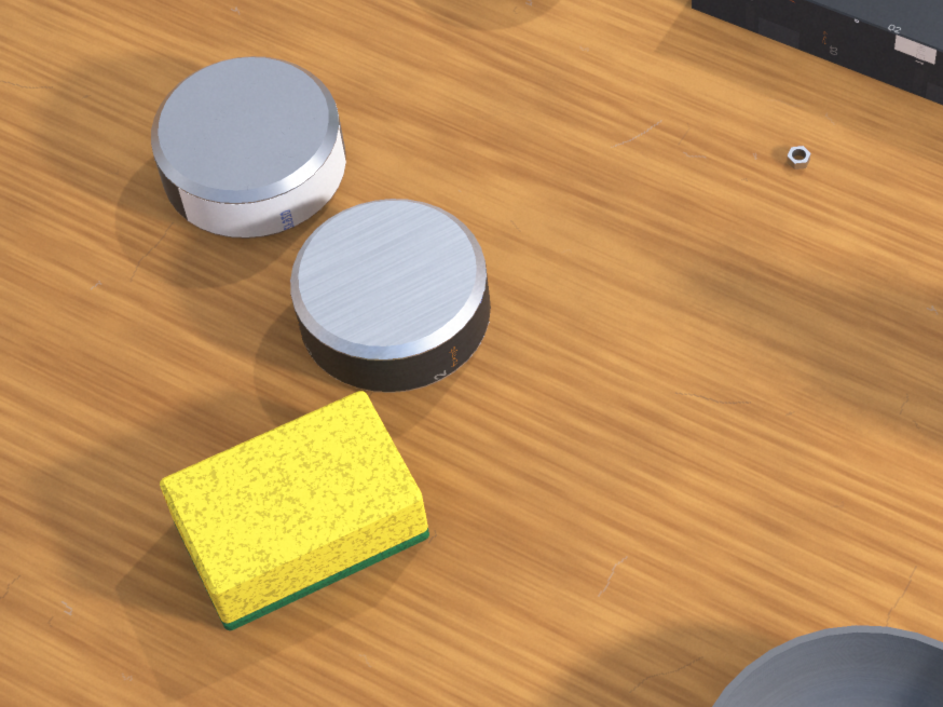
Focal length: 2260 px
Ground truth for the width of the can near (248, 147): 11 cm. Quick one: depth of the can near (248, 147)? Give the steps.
Real span: about 11.0 cm (your figure)
Edge pixels: (156, 165), (341, 128)
Span in the image = sqrt((341 - 156)^2 + (165 - 128)^2) = 189 px
Distance from the camera = focal length * real span / span in the image = 2260 * 11.0 / 189 = 131.5 cm
